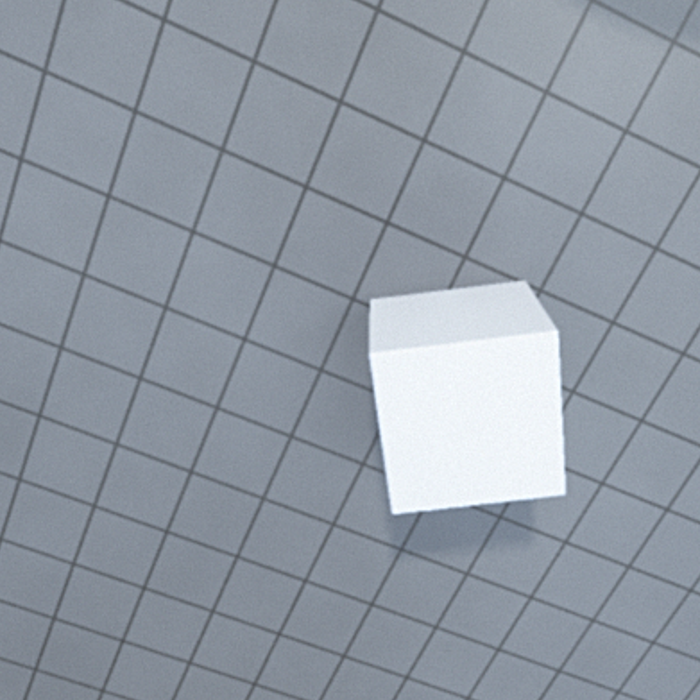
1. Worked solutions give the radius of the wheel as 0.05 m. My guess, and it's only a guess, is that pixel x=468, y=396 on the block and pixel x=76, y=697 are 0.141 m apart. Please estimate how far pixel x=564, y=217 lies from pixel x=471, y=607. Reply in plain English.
Roughly 0.131 m.
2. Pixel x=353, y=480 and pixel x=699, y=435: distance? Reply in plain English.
Roughly 0.106 m.
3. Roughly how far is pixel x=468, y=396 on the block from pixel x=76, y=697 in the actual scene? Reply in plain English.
About 0.189 m.
